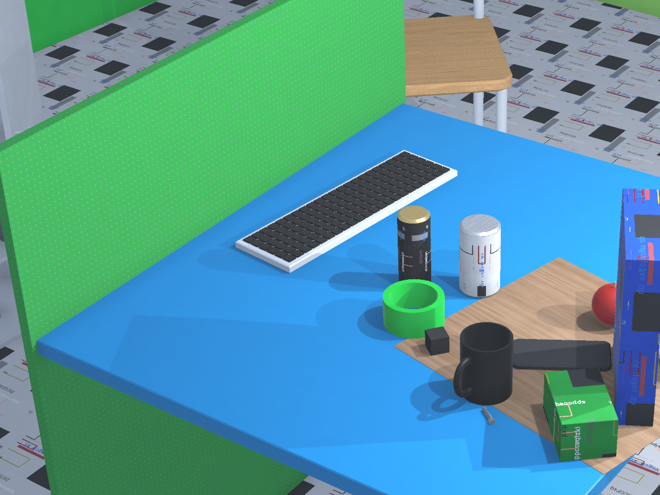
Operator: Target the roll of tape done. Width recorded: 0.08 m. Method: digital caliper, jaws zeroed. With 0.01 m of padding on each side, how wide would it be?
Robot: 0.1 m.
